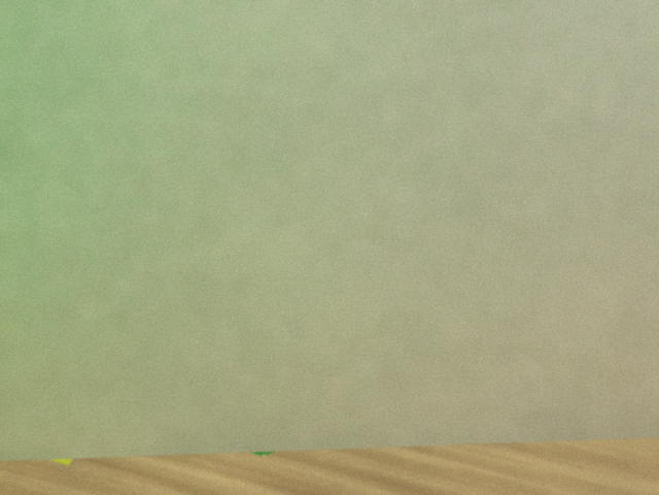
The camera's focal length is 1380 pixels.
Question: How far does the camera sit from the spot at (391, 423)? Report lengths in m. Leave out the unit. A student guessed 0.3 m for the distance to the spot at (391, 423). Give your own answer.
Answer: 0.37

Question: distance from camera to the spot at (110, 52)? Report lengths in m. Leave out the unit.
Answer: 0.288

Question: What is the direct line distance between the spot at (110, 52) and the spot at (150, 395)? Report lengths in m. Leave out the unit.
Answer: 0.106

